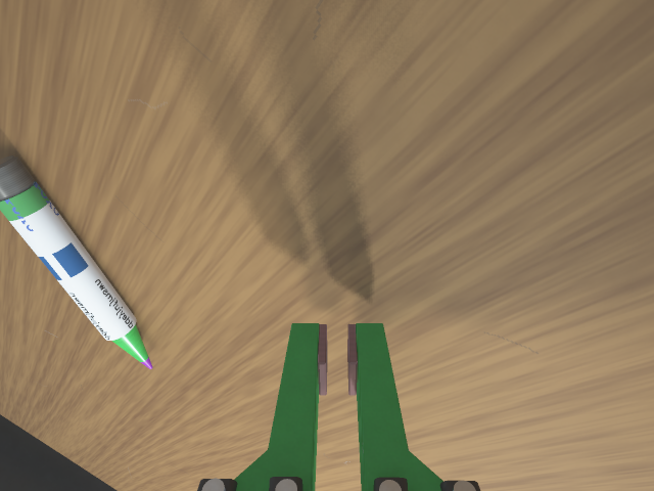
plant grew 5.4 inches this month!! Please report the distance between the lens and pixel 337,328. 6 inches.
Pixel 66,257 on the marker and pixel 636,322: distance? 7.6 inches.
